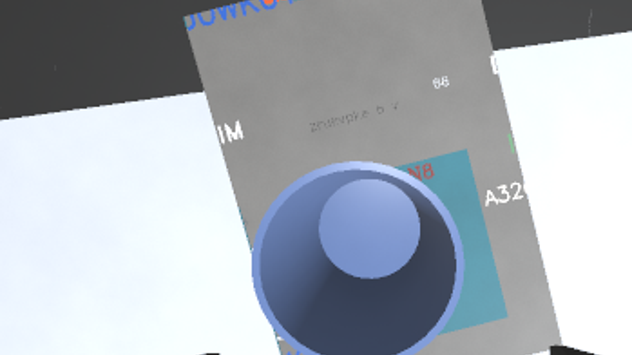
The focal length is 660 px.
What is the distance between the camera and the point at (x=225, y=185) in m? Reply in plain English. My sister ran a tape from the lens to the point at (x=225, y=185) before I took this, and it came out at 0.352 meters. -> That's 0.352 meters.
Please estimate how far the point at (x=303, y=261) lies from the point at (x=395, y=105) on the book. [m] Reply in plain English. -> It comes to 0.086 meters.
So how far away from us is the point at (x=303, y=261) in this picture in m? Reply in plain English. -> The depth is 0.294 meters.
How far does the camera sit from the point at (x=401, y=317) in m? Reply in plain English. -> 0.271 meters.
